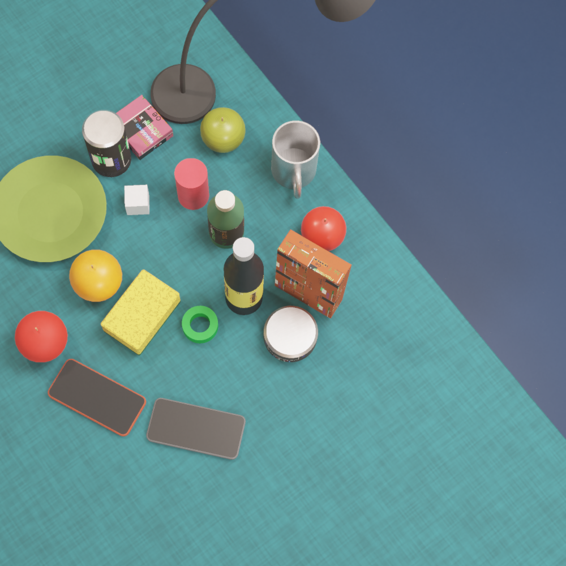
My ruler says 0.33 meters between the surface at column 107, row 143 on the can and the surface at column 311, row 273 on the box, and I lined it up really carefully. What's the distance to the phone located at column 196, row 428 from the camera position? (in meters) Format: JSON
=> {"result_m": 1.47}
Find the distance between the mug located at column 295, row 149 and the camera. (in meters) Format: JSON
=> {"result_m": 1.61}
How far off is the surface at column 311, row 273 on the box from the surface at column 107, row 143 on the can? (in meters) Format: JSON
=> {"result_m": 0.33}
